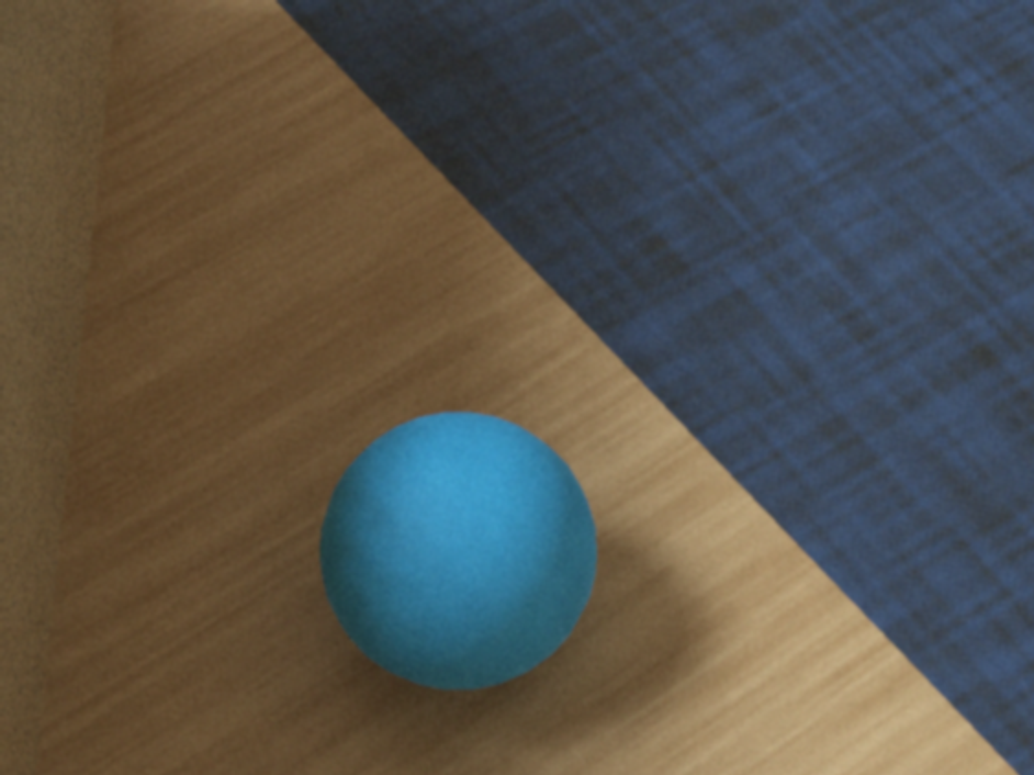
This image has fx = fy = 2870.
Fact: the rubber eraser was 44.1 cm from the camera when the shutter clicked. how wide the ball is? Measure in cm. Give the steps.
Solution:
Depth ~ 57.5 cm
Edges: (320, 551), (595, 551)
Size in the image = 595 - 320 = 275 px
Real size = depth * size in the image / focal length = 57.5 * 275 / 2870 = 5.5 cm
